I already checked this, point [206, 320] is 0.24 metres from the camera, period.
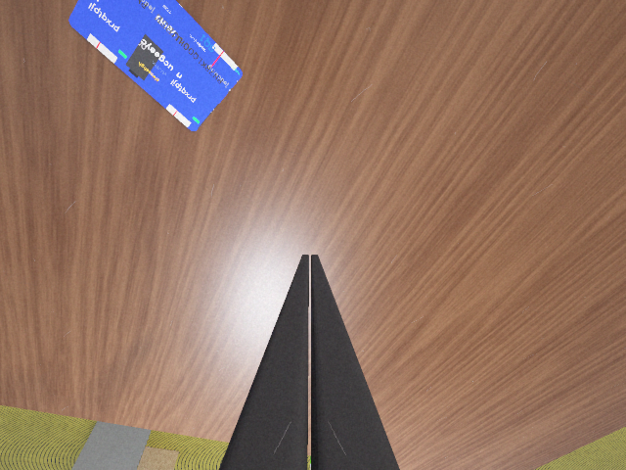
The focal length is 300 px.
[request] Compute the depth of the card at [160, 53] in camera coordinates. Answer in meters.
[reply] 0.138 metres
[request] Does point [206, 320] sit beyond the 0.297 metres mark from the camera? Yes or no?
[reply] no
